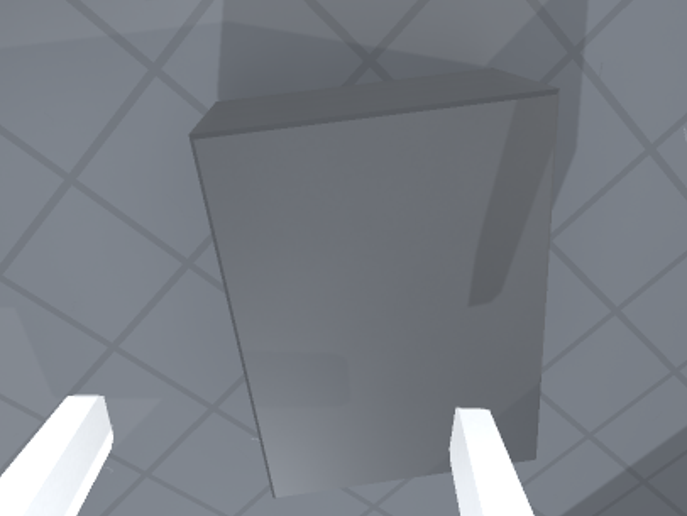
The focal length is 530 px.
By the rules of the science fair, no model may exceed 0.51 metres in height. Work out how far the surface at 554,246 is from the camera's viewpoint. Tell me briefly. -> It's 0.142 metres away.
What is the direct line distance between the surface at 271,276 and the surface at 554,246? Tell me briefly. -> About 0.081 metres apart.
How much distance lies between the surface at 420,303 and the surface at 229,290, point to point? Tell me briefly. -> 0.037 metres
